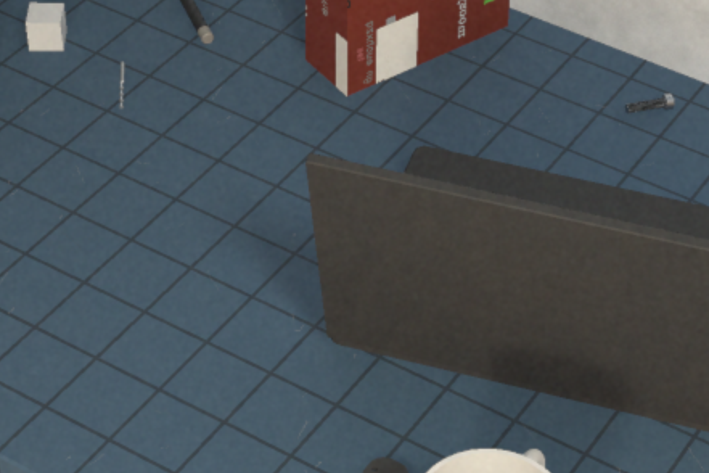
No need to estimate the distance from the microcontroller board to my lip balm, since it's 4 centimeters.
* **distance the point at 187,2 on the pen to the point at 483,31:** 24 centimeters
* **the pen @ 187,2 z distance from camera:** 162 centimeters
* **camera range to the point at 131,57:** 158 centimeters
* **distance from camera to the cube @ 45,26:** 157 centimeters
